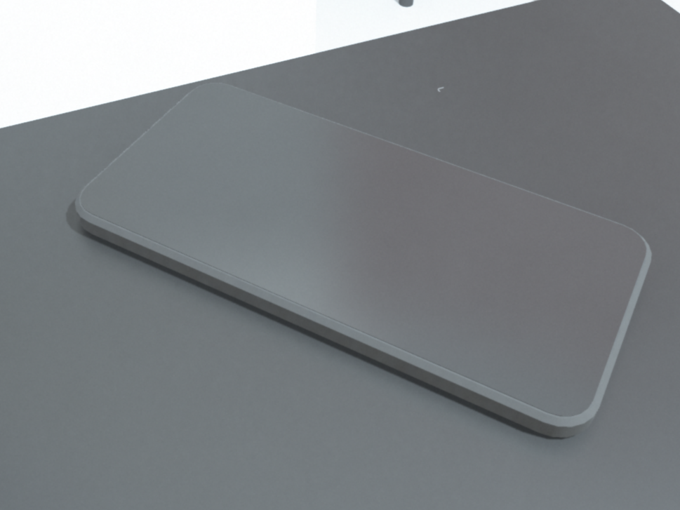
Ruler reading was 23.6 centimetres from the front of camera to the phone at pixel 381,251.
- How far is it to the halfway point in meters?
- Going by the figure you gave, it's 0.118 metres.
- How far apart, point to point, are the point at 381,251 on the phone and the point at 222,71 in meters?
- It comes to 0.546 metres.
